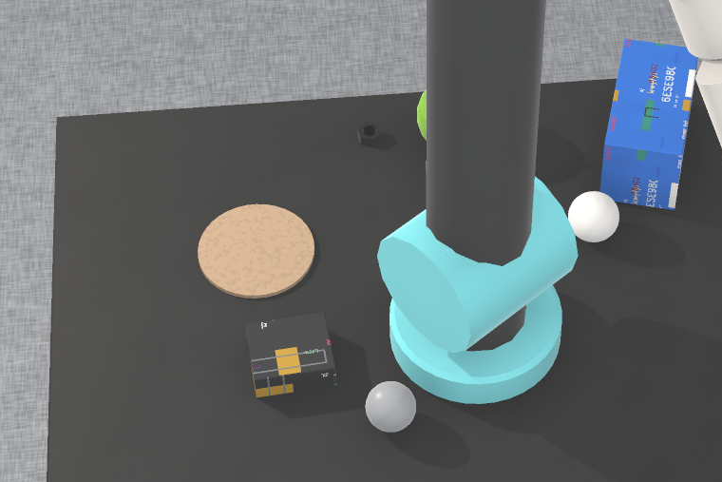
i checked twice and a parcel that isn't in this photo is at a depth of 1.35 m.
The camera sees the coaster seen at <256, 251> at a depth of 1.76 m.
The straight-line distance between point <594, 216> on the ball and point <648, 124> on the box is 0.09 m.
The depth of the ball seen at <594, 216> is 1.73 m.
